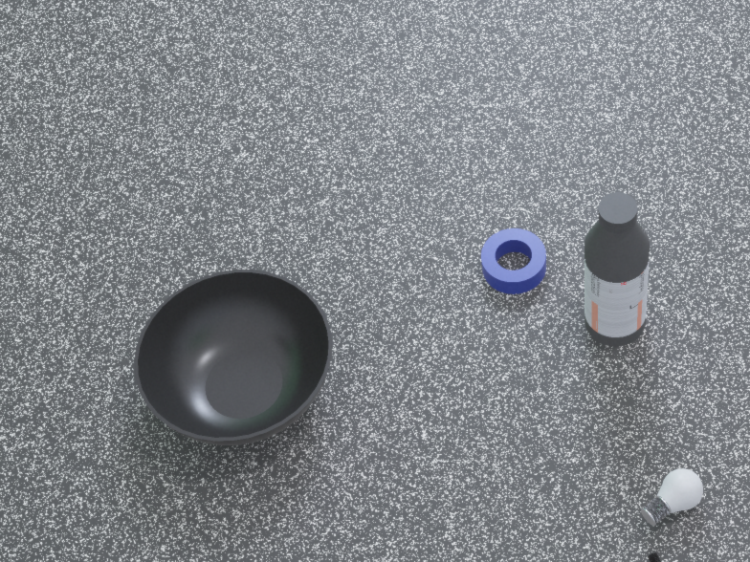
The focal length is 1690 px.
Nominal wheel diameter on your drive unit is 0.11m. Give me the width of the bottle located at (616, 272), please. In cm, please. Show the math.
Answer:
Distance: about 134.2 cm
Edge pixels: (584, 269), (648, 269)
Apparent size = 648 - 584 = 64 px
Actual size = distance * apparent size / focal length = 134.2 * 64 / 1690 = 5.1 cm
